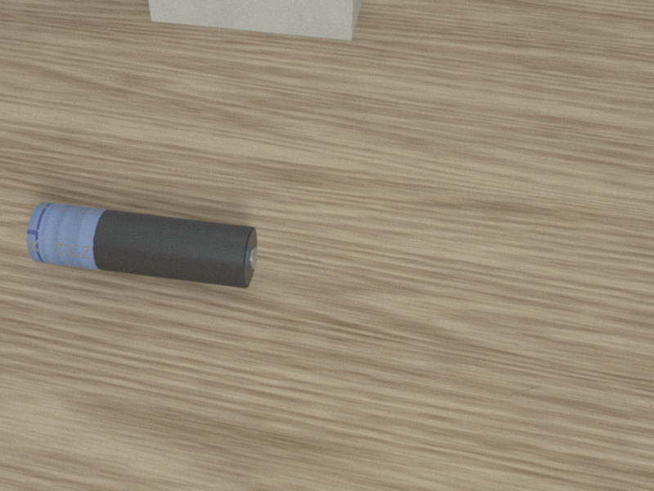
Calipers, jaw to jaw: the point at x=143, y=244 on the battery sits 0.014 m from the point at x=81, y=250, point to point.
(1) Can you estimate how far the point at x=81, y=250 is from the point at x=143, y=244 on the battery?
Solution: 0.014 m
